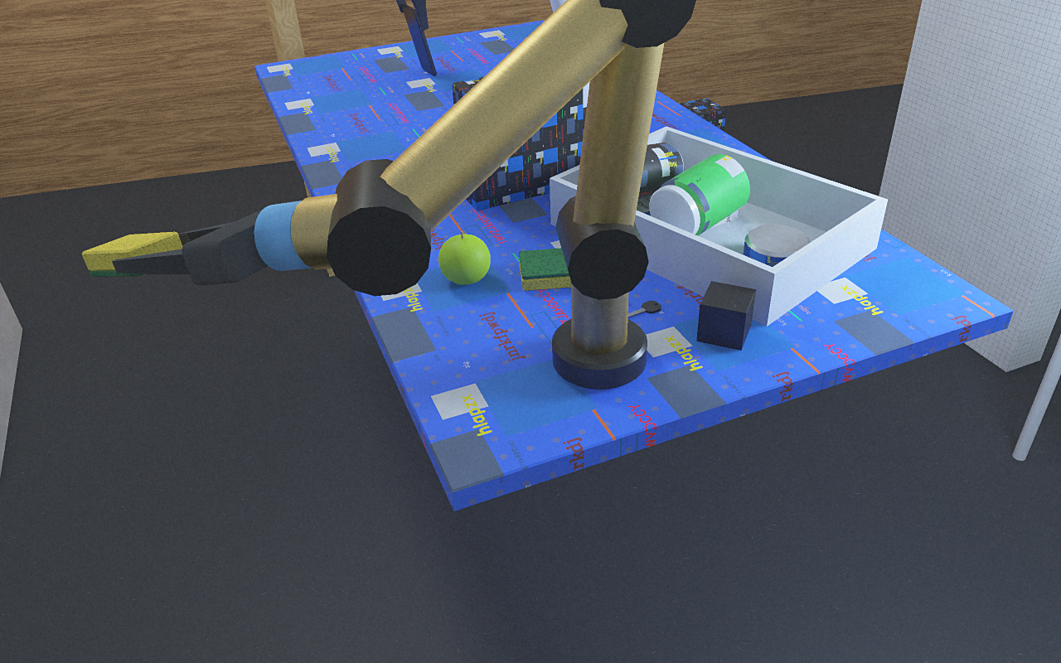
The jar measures 0.081 metres across.
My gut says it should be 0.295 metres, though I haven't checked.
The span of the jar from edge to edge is 0.081 metres.
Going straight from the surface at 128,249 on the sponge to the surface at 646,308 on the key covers 0.591 metres.
